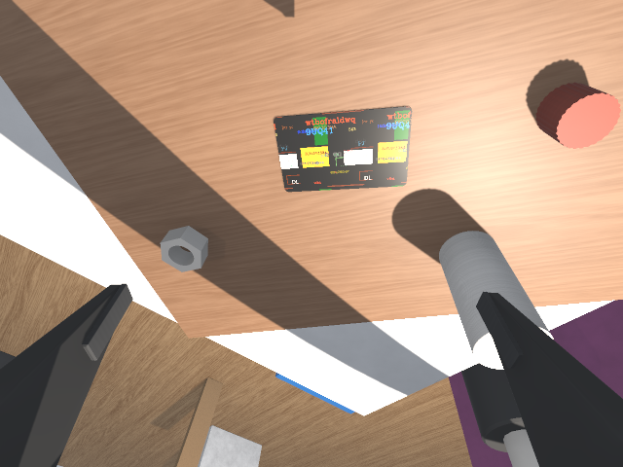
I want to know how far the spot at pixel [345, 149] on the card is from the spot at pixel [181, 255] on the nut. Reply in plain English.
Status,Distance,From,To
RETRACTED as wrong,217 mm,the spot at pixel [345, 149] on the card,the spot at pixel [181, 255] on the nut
162 mm or so.
